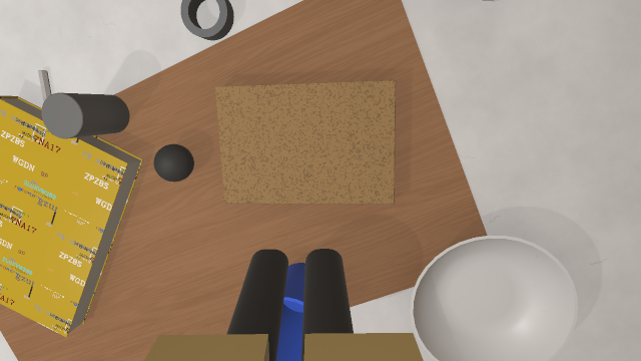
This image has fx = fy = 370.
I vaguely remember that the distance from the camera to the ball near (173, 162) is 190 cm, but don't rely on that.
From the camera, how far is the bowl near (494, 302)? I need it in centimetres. The camera is separated from the bowl near (494, 302) by 39.8 centimeters.
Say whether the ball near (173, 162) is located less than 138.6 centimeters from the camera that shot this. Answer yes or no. yes
